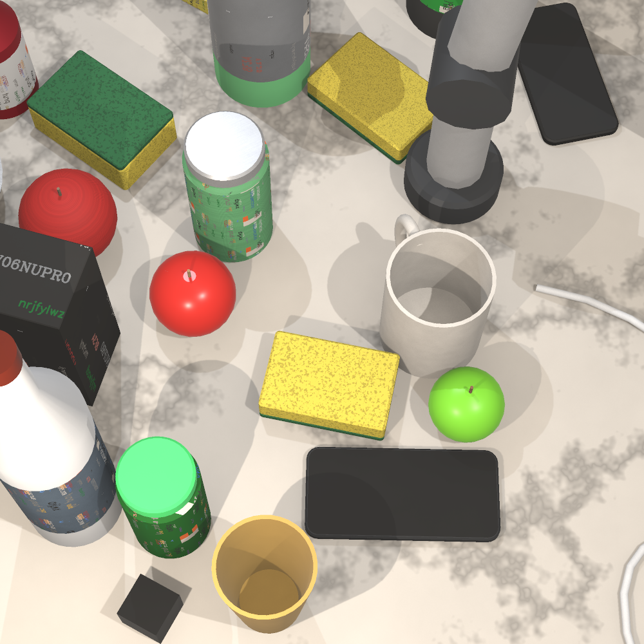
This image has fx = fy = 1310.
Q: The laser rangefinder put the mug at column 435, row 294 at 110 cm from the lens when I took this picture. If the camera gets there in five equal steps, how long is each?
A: 22 cm
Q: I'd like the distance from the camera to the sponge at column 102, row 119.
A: 112.5 cm
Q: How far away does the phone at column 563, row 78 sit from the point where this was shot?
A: 118.5 cm
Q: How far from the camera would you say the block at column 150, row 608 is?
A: 96.1 cm
